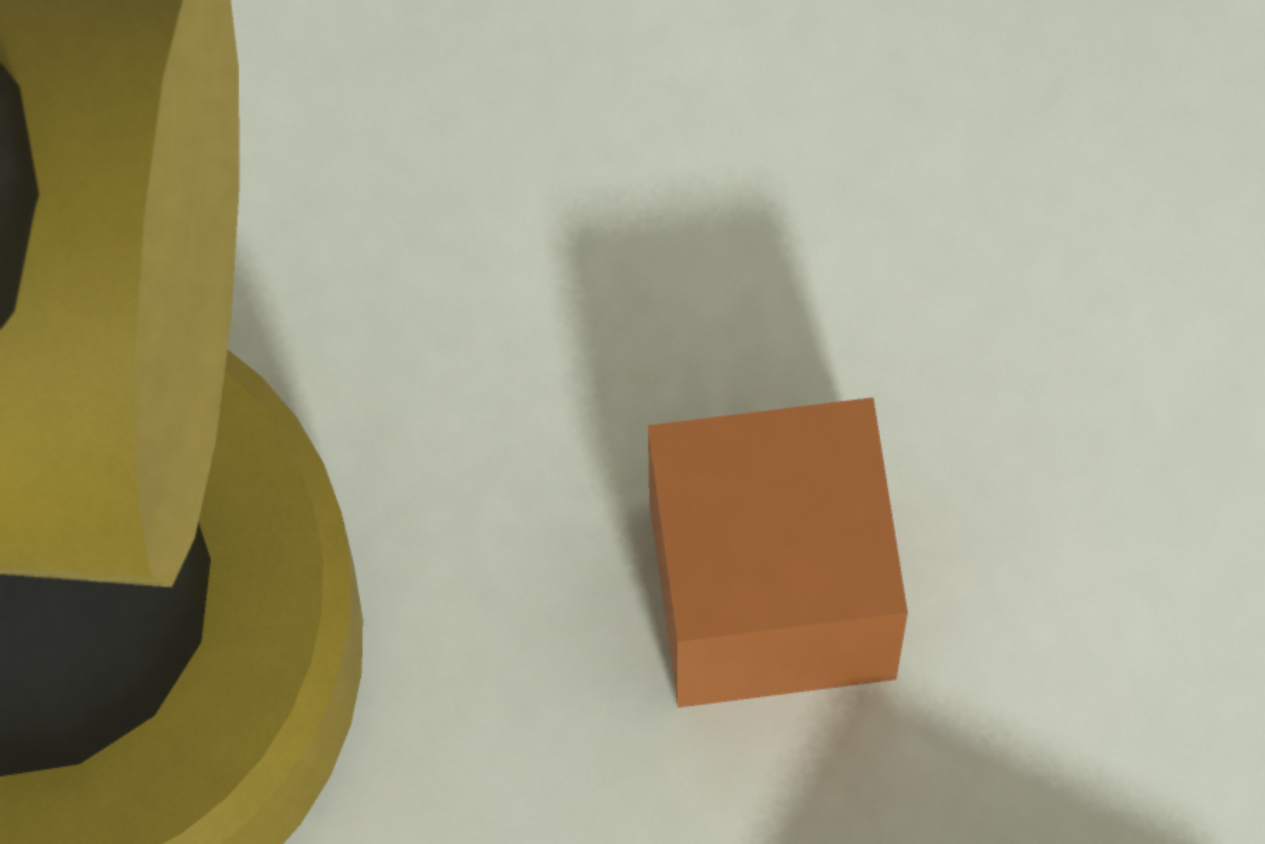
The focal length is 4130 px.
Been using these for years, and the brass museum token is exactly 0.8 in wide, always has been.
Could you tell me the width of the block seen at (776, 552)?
Something like 1.5 in.

